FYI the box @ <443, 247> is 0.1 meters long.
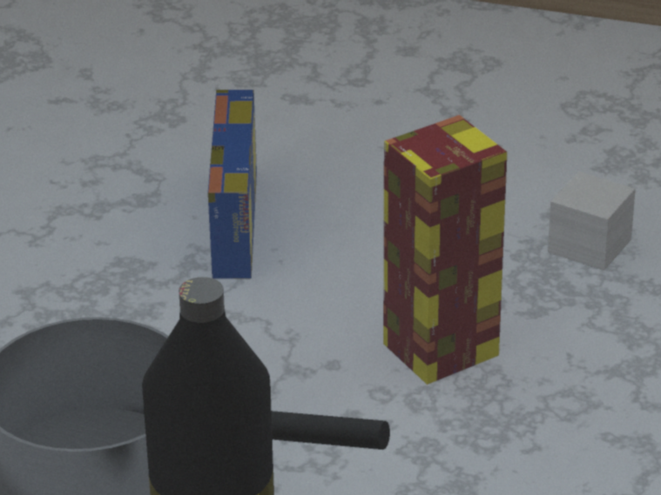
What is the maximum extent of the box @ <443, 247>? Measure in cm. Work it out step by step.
Actual span = 10.0 cm (given)
Answer: 10.0 cm
